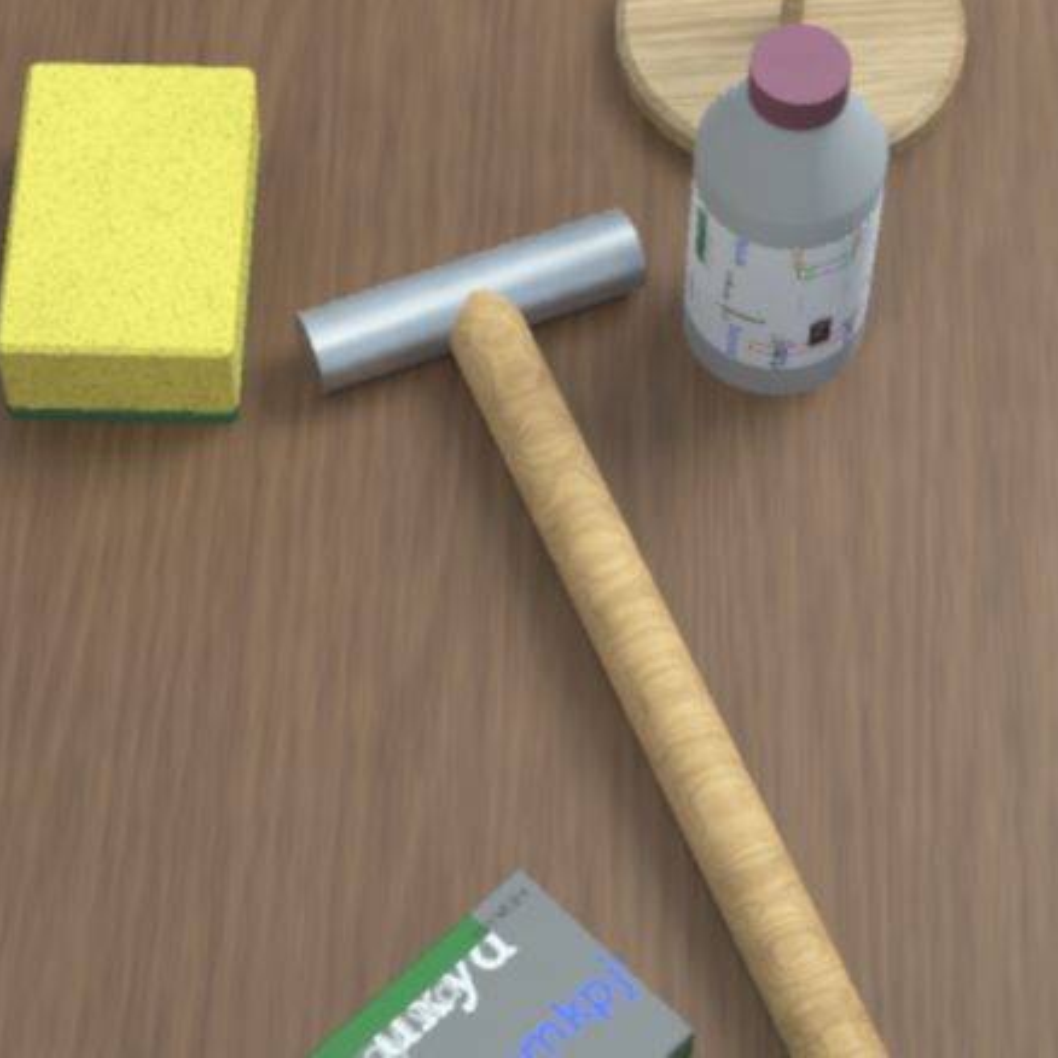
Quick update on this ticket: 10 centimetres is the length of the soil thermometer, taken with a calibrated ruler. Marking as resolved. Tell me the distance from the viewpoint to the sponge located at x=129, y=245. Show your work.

Actual size ≈ 11.8 cm
Edges: (114, 421), (141, 65)
Size in the image = √((141 - 114)² + (421 - 65)²) = 357 px
Focal length ≈ 3690 px
Depth = focal length · actual size / size in the image = 3690 · 11.8 / 357 = 122.0 cm
